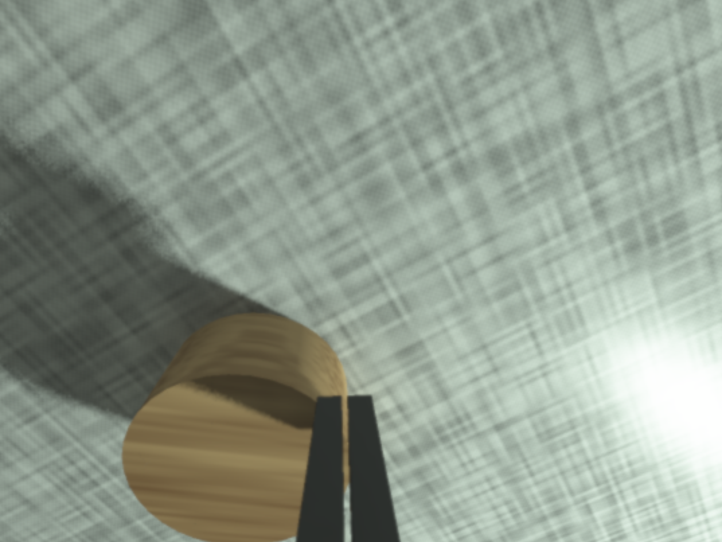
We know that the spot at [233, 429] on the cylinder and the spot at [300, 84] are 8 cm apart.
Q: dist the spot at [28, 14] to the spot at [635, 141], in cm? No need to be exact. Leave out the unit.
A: 14
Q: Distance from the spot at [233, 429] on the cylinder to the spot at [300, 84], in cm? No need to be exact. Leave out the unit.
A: 8
